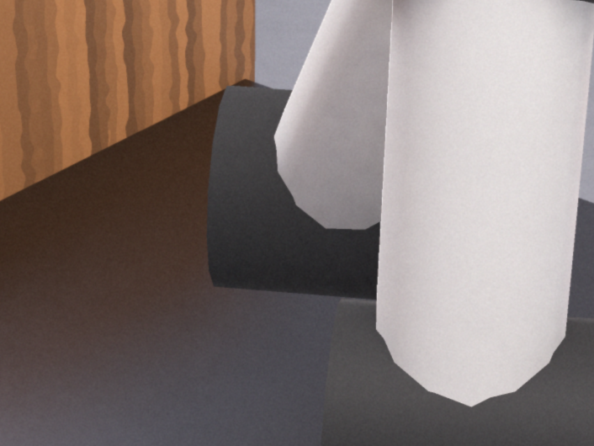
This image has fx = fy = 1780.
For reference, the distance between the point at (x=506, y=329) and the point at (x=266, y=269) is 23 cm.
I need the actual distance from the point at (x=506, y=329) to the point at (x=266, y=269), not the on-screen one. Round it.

23 cm

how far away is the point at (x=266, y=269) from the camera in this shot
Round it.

105 cm

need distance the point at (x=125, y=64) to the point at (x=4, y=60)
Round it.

15 cm

